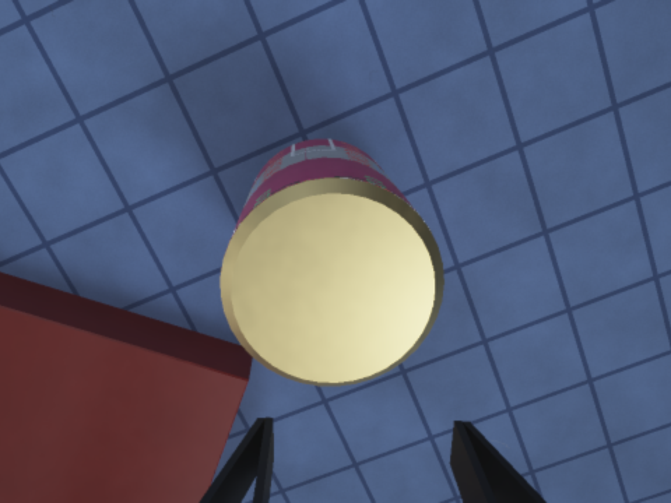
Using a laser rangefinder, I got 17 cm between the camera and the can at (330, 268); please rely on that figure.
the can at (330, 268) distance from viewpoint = 17 cm.
